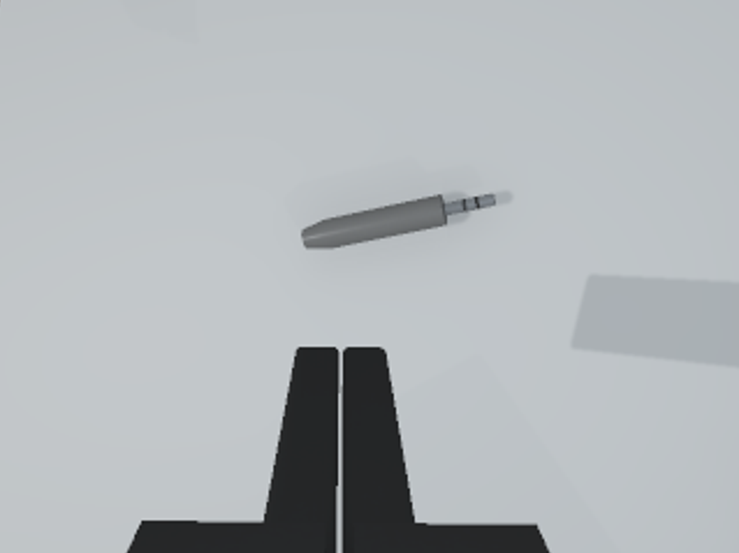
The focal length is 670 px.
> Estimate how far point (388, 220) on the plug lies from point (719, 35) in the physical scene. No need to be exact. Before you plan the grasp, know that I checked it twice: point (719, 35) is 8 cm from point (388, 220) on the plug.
8 cm.
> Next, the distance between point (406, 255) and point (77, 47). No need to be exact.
11 cm.
